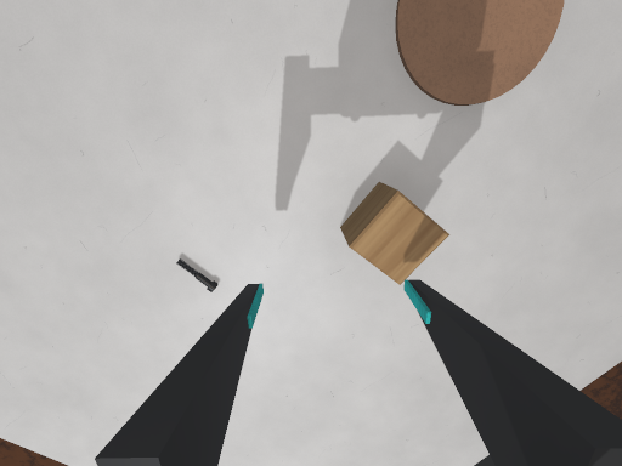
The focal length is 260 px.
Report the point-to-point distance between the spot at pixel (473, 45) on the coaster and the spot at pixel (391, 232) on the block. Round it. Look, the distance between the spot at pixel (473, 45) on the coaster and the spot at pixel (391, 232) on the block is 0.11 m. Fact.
0.11 m
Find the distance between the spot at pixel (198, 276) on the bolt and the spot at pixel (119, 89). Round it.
0.12 m
